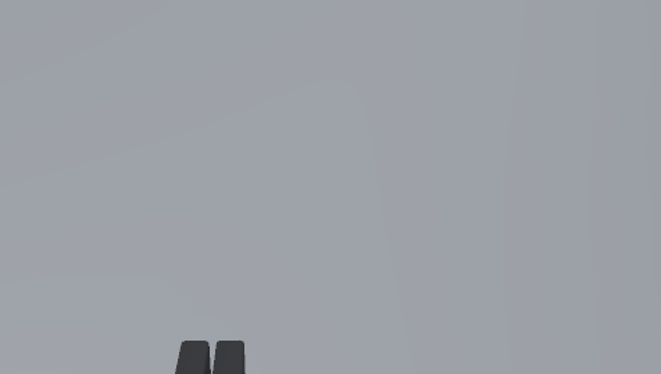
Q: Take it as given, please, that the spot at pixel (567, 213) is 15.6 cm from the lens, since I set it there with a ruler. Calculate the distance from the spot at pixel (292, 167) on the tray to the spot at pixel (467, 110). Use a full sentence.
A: Measured point to point, the spot at pixel (292, 167) on the tray and the spot at pixel (467, 110) are 3.9 cm apart.
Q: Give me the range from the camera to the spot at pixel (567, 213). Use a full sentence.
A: The spot at pixel (567, 213) sits 15.6 cm from the camera.
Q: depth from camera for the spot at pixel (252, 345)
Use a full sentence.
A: The distance between the lens and the spot at pixel (252, 345) is 14.4 cm.
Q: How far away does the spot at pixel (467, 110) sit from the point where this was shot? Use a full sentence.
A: The distance between the lens and the spot at pixel (467, 110) is 15.9 cm.
